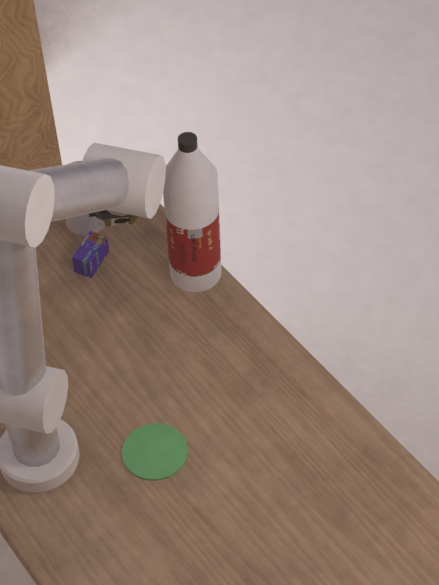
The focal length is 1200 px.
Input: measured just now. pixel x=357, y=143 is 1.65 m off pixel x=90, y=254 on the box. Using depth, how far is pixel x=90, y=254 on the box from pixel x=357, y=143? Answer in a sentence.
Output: It comes to 1.65 m.
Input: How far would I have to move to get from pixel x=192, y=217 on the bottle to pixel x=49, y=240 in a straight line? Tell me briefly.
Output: Straight line: 0.43 m.
